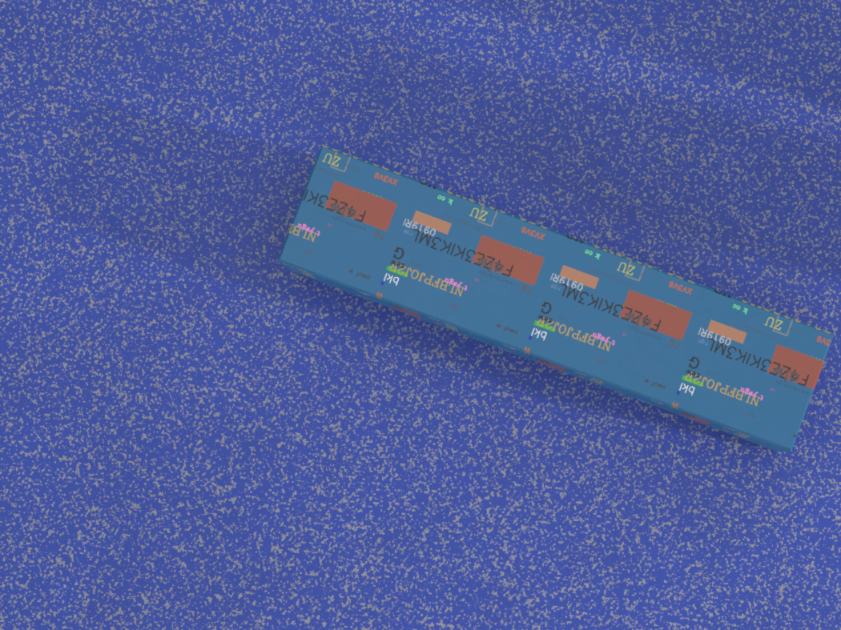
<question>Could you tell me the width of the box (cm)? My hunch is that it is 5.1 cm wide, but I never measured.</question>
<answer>4.6</answer>
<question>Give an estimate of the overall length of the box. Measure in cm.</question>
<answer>19.3</answer>
